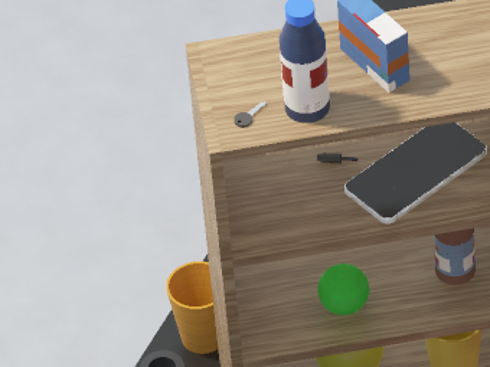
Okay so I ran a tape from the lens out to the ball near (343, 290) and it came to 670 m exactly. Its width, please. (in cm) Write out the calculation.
670 m can't be right, so I'll go by the picture.
Distance ≈ 446.3 cm
Edge pixels: (319, 289), (368, 289)
Size in pixels = 368 - 319 = 49 px
Focal length ≈ 4090 px
Real size = distance * size in pixels / focal length = 446.3 * 49 / 4090 = 5.3 cm
